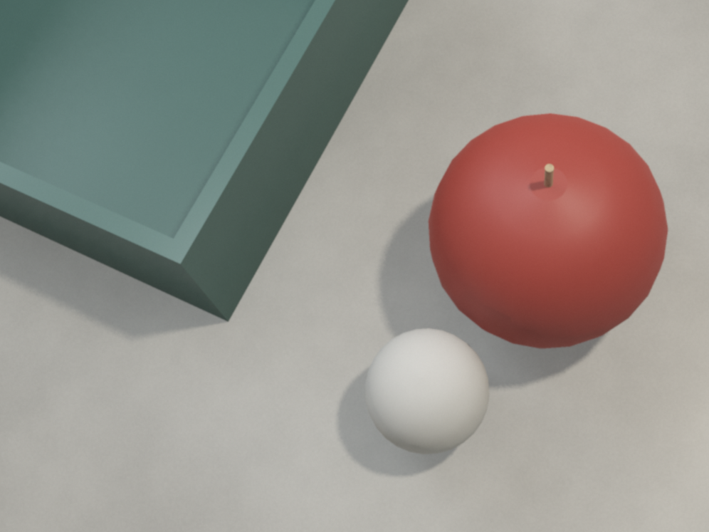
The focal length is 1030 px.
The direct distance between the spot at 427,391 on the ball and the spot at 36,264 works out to 6.6 inches.
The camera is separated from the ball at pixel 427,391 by 12.2 inches.
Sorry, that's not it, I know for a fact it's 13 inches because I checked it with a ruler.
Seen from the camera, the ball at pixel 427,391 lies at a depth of 13 inches.
